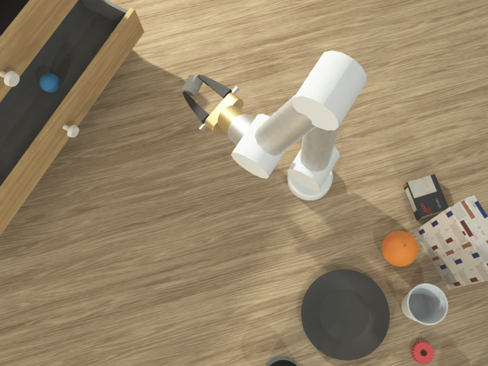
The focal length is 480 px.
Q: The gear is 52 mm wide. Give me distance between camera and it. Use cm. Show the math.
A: True size ~ 5.2 cm (from the question)
Opposite edges: (411, 351), (433, 354)
Size in pixels = sqrt((433 - 411)**2 + (354 - 351)**2) = 22 px
Distance = focal length * true size / size in pixels = 480 * 5.2 / 22 = 113.5 cm
